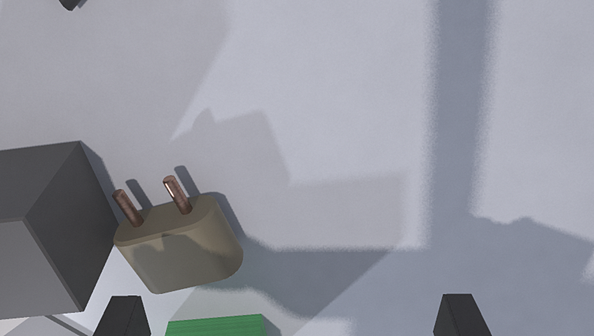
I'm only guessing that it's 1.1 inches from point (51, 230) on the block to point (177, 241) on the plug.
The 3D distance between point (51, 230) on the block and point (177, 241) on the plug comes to 1.5 inches.
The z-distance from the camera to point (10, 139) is 6.2 inches.
